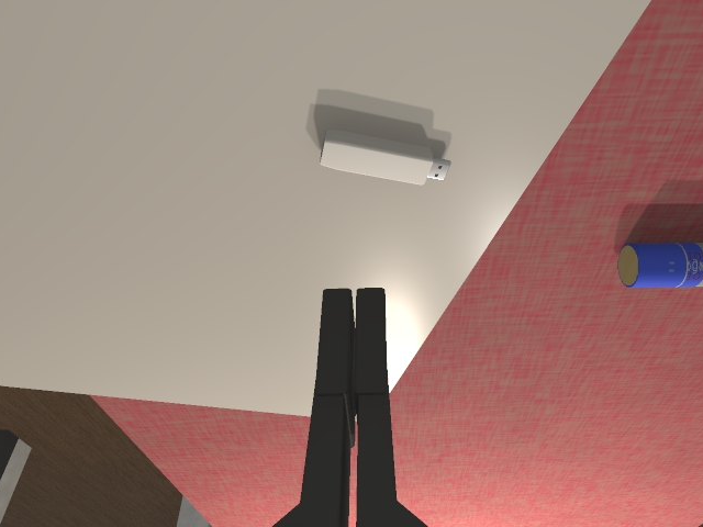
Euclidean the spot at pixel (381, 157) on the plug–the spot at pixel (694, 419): 32 cm
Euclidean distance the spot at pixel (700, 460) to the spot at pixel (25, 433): 273 cm
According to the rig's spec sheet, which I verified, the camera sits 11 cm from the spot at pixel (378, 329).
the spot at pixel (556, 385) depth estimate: 29 cm
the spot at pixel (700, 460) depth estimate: 38 cm
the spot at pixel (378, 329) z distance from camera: 11 cm
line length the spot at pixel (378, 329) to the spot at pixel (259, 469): 32 cm
